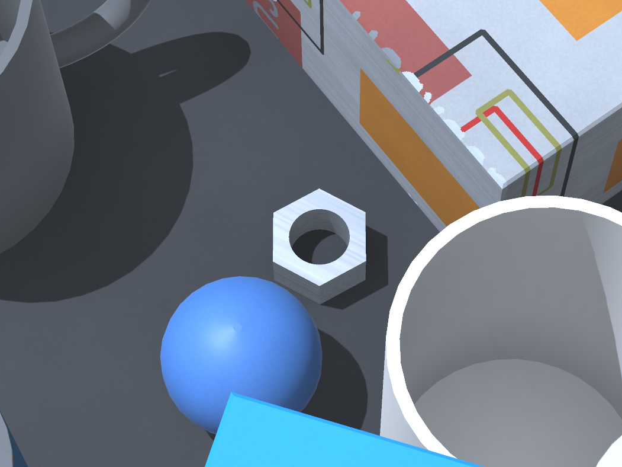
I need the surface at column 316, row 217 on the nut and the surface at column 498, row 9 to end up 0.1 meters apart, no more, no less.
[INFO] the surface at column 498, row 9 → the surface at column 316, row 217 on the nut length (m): 0.081
